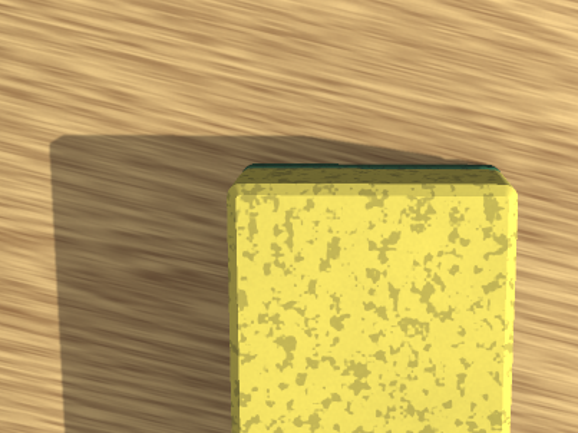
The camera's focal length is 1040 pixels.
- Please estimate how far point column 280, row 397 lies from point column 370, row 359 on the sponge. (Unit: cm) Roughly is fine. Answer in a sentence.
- I'd say 2 cm.
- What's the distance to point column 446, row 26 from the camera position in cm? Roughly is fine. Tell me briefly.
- Roughly 22 cm from the viewpoint.
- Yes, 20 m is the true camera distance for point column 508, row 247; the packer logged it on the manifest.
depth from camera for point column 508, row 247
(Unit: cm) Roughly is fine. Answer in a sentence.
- Roughly 20 cm. The 20 m figure must have the wrong number or unit.
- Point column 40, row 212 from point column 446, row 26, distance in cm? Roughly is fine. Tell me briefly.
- About 10 cm, straight-line.
